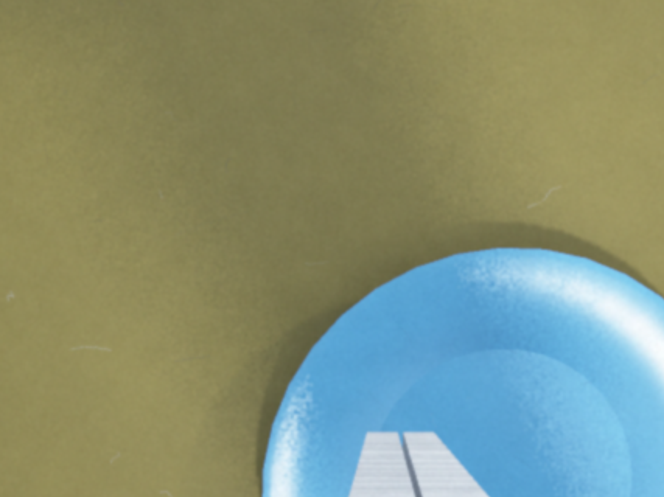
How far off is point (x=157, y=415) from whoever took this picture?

234 mm

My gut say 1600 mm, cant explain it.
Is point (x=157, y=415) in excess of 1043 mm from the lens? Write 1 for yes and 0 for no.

0

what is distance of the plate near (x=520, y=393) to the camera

229 mm

